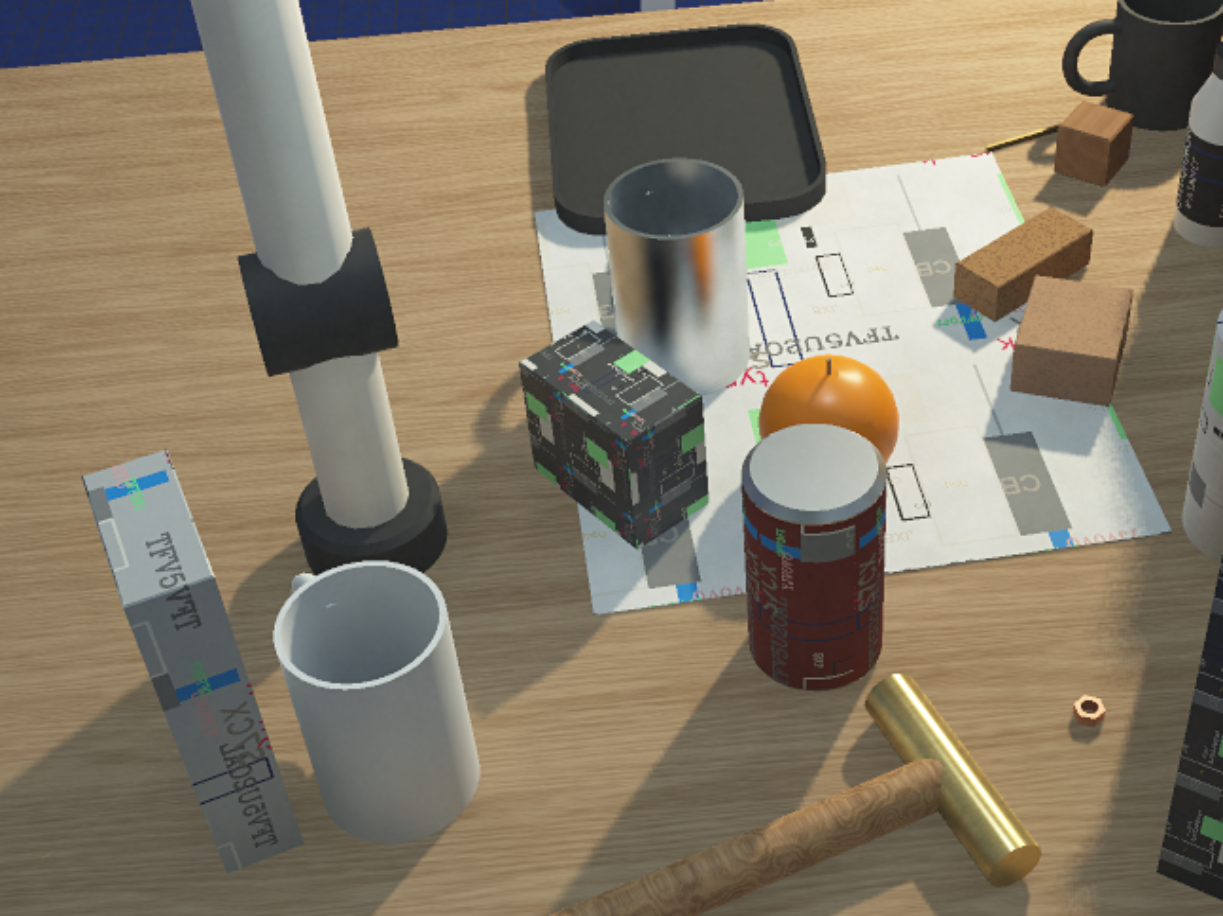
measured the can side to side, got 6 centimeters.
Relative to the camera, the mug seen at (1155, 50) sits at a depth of 113 centimeters.
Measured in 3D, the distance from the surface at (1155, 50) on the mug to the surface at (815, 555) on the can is 51 centimeters.
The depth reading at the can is 79 centimeters.
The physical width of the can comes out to 6 centimeters.
